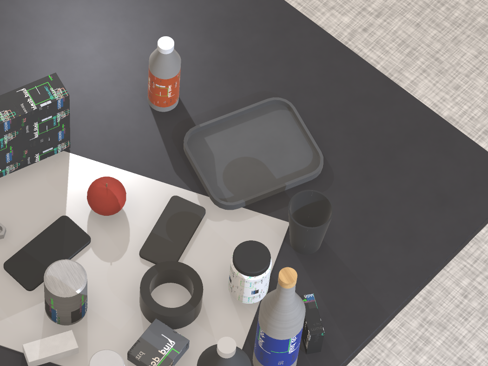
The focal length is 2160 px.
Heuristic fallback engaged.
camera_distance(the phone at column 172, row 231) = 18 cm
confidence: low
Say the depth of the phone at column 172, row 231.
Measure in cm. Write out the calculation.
True span ~ 6.8 cm
Endpoints: (156, 223), (188, 242)
Span in pixels = sqrt((188 - 156)**2 + (242 - 223)**2) = 37 px
Depth = focal length * true span / span in pixels = 2160 * 6.8 / 37 = 397.0 cm
